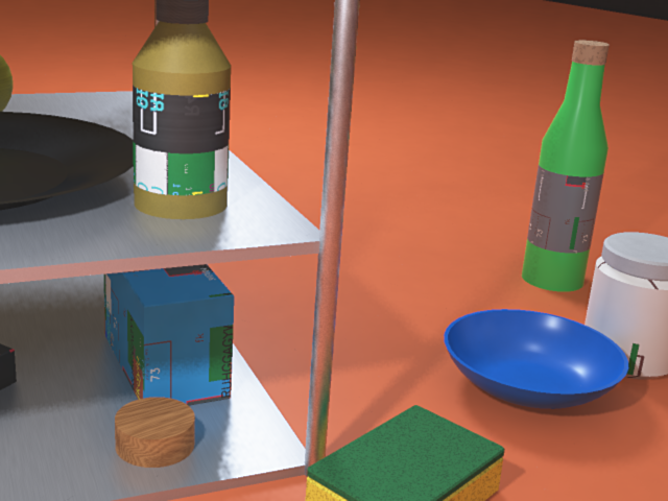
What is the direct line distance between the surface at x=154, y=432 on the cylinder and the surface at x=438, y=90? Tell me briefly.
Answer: About 51.7 inches.
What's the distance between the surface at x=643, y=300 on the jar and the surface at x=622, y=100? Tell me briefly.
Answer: 46.1 inches or so.
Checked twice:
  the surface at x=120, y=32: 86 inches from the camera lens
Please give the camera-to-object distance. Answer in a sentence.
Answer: It's 86 inches away.
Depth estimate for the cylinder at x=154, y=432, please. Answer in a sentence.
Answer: The depth is 22.4 inches.
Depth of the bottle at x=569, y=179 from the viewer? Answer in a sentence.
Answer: It's 33.7 inches away.
